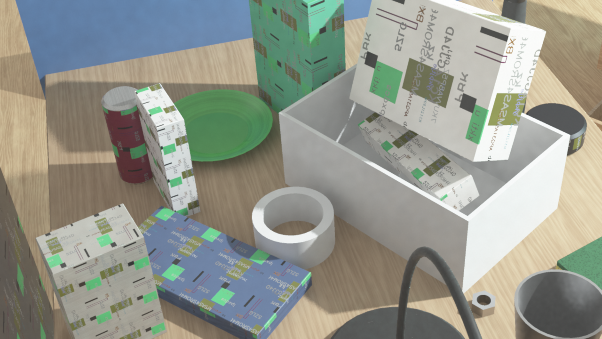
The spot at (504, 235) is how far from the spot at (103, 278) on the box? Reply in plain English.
My estimate is 46.9 cm.
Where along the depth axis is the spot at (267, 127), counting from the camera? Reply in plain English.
Estimated at 127.3 cm.
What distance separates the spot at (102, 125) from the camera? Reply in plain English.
That's 133.2 cm.
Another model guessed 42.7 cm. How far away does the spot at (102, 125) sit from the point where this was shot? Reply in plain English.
The spot at (102, 125) sits about 133.2 cm away.
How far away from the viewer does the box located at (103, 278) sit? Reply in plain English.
I'd say 92.2 cm.
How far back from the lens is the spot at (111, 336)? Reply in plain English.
Roughly 97.7 cm.
